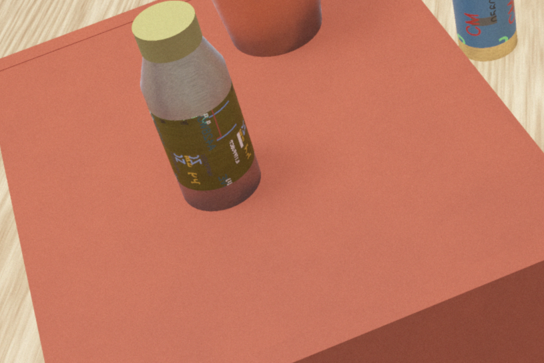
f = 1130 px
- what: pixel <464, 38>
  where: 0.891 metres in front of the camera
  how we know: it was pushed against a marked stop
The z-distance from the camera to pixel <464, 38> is 0.891 metres.
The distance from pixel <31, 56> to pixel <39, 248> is 0.158 metres.
